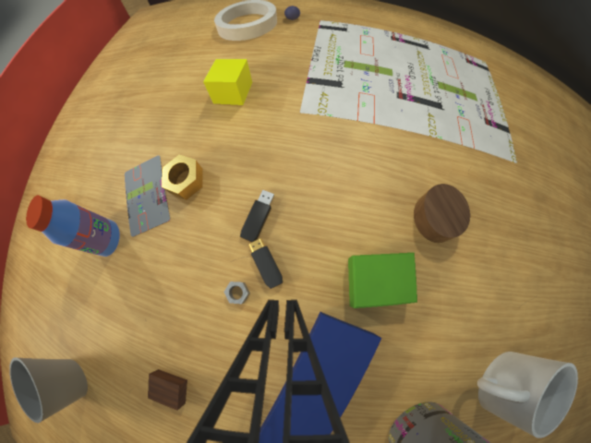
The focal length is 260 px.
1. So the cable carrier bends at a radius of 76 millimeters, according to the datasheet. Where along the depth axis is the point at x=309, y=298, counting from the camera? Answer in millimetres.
Roughly 222 millimeters
